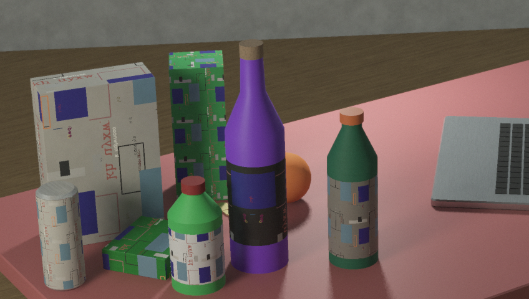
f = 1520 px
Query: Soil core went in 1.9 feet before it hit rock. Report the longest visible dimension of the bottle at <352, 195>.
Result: About 0.7 feet, I think.
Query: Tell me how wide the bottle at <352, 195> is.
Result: That'd be about 0.2 feet.
